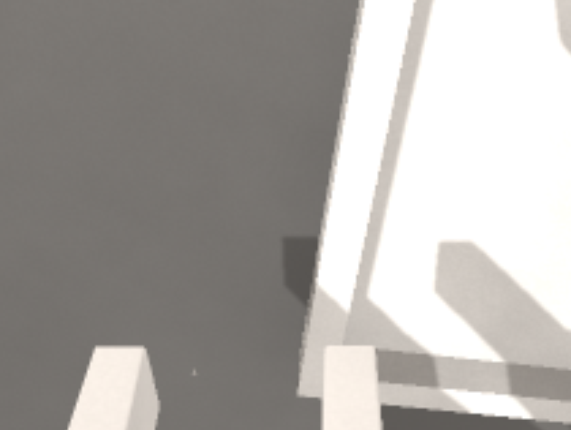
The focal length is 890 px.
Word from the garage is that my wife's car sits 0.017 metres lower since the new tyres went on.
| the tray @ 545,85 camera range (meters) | 0.148 |
